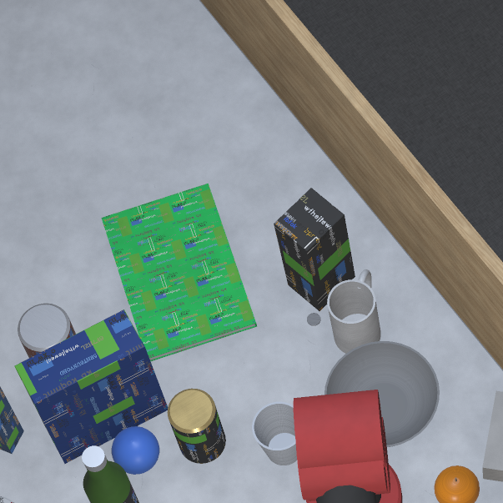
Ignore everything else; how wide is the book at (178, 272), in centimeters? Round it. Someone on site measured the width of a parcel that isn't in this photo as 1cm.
16cm
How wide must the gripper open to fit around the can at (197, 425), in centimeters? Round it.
6cm
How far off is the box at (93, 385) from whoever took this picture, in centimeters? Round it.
327cm
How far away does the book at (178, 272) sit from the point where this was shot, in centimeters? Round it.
353cm
